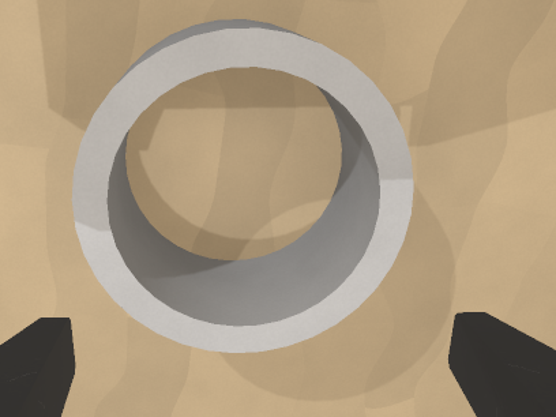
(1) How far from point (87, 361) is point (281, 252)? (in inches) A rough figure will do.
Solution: 3 inches
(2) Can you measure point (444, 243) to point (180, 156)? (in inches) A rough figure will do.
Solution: 4 inches
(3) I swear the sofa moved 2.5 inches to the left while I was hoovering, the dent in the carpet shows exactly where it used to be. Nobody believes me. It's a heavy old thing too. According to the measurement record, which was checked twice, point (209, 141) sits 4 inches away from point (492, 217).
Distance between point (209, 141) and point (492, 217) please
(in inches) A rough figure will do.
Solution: 4 inches
